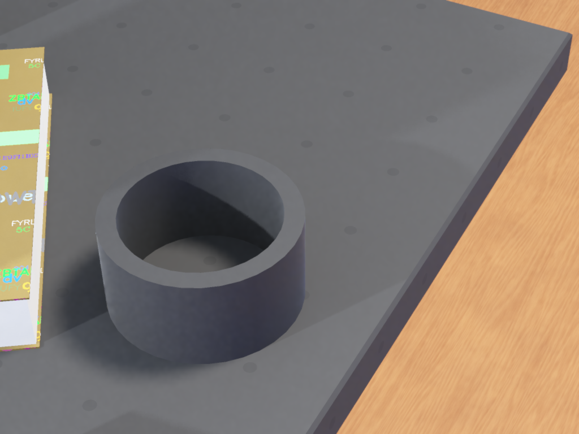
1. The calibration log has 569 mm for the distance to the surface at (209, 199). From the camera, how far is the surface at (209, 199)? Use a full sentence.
In camera coordinates, the surface at (209, 199) has a depth of 569 mm.
